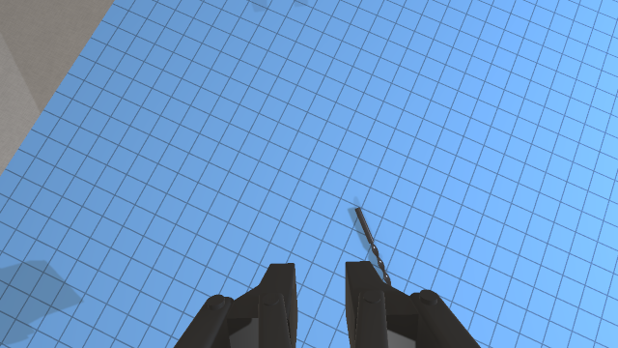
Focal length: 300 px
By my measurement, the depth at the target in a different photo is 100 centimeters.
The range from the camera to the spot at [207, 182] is 19.5 centimeters.
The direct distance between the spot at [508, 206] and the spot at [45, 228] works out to 29.6 centimeters.
